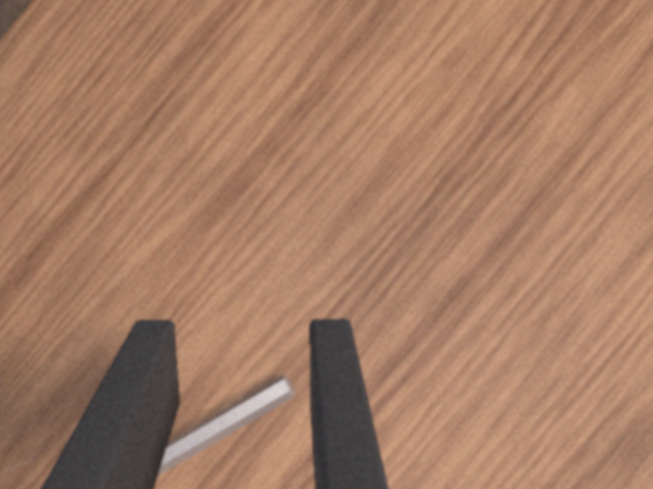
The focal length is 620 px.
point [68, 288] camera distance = 0.2 meters
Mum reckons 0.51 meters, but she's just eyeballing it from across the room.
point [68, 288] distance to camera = 0.2 meters
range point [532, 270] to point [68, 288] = 0.14 meters
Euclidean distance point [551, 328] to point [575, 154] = 0.05 meters
